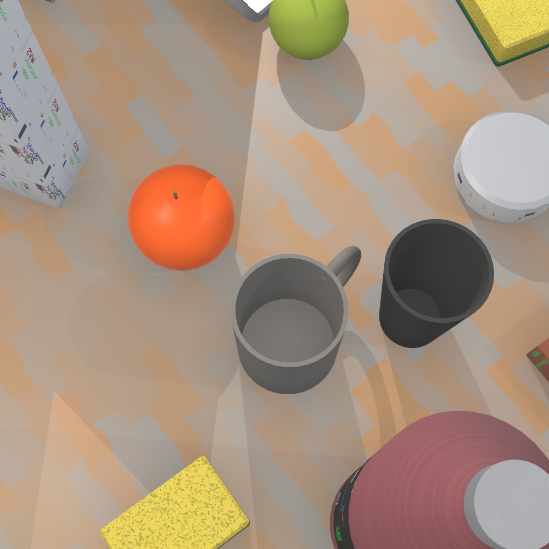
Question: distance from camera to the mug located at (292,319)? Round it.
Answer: Roughly 0.61 m from the viewpoint.

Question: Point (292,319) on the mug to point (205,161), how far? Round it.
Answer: About 0.15 m, straight-line.

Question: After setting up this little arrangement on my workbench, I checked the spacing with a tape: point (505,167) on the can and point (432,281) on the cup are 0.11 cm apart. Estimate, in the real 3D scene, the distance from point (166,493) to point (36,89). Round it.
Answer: 0.29 m

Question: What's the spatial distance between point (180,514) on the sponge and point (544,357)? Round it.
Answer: approx 0.28 m

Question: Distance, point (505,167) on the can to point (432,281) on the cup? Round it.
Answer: About 0.11 m, going by the photo. Is 0.11 cm a typo?

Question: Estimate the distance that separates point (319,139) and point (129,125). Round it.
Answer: Looks like 0.16 m.

